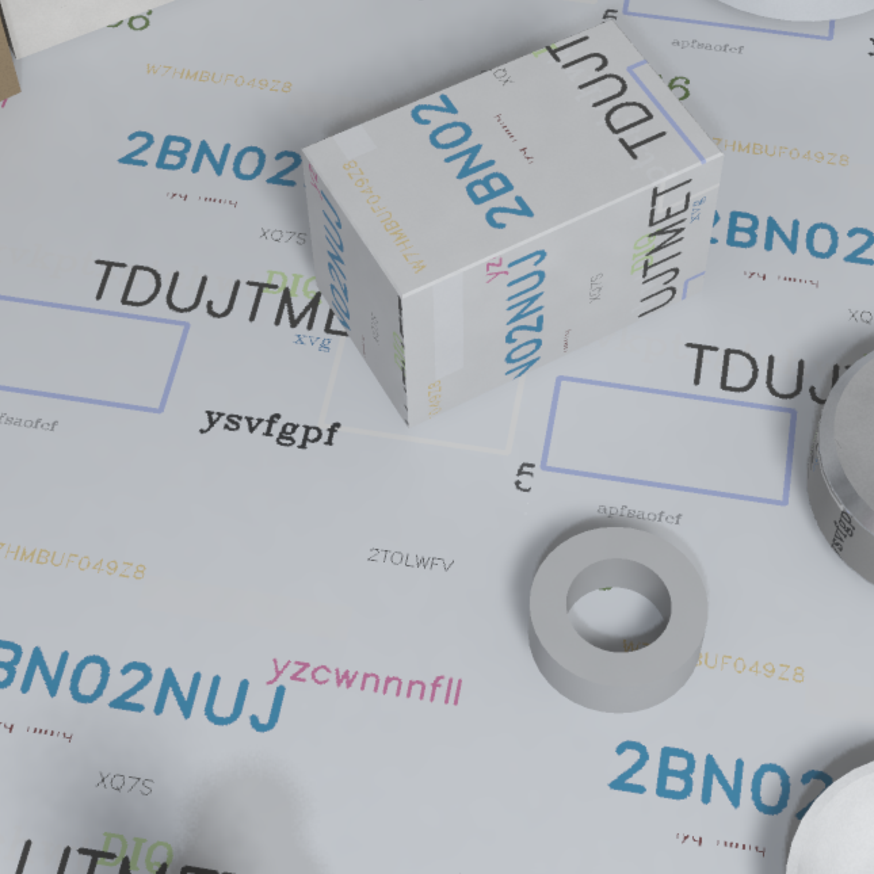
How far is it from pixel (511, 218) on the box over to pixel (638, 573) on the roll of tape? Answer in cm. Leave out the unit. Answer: 11.7
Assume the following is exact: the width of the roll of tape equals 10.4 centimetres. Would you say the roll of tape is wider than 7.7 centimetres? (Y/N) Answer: Y
